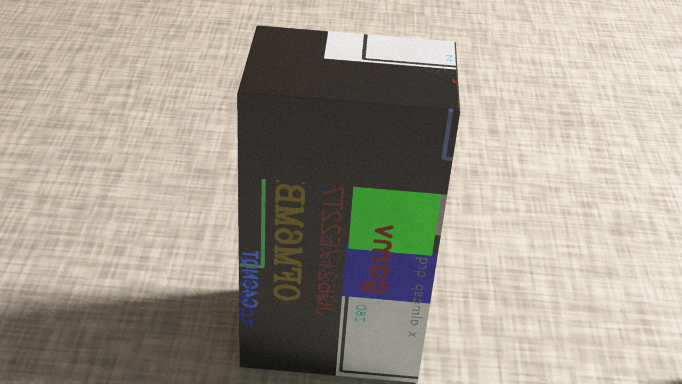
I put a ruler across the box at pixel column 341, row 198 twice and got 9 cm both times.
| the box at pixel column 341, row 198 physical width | 9 cm |
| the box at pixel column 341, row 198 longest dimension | 17.2 cm |
